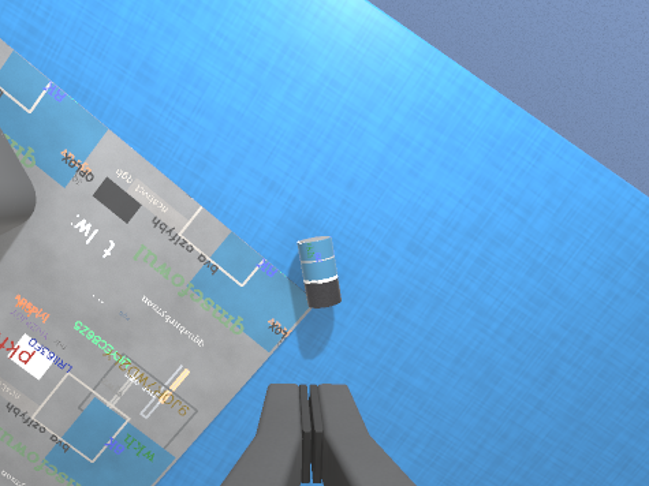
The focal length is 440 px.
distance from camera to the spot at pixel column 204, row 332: 35 centimetres
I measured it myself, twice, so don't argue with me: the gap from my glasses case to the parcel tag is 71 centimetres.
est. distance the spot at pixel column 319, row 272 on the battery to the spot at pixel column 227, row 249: 7.6 centimetres
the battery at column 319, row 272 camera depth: 32.2 centimetres
